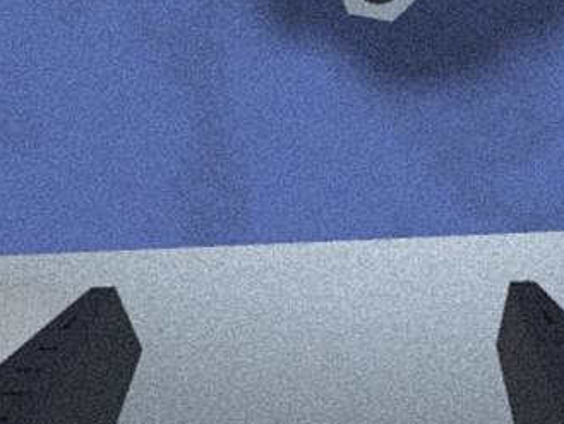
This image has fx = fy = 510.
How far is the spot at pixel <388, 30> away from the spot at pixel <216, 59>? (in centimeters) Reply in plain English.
8.5 cm or so.
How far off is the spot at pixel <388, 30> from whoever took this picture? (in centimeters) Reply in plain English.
I'd estimate 23 cm.
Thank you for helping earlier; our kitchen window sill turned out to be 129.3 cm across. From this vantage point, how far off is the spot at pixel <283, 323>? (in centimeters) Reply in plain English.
238.3 cm from the camera.
